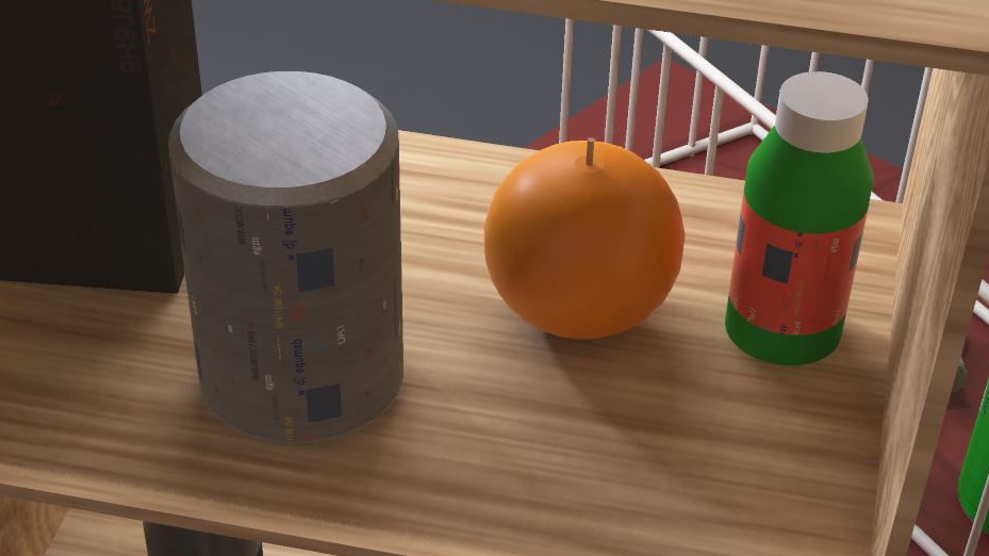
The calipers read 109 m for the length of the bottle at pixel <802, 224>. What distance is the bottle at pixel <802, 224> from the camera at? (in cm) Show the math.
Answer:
109 m can't be right, so I'll go by the picture.
Actual span ≈ 10.9 cm
Opposite edges: (774, 362), (829, 72)
Span in the image = sqrt((829 - 774)^2 + (362 - 72)^2) = 295 px
Focal length ≈ 1760 px
Depth = focal length * actual span / span in the image = 1760 * 10.9 / 295 = 65.0 cm
